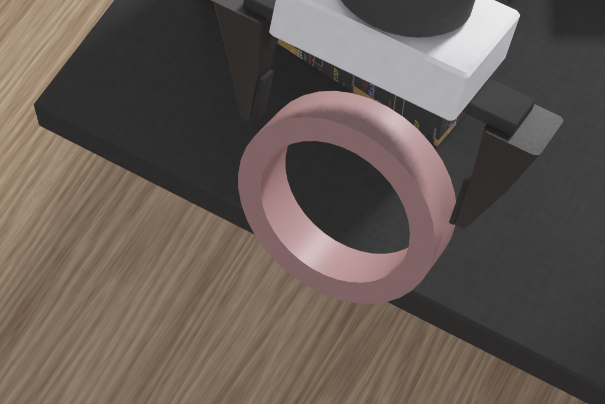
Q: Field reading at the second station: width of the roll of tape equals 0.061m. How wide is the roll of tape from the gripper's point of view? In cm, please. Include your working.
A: Physical span ≈ 6.1 cm (as stated)
There's nothing to calculate: the width is 6.1 cm.
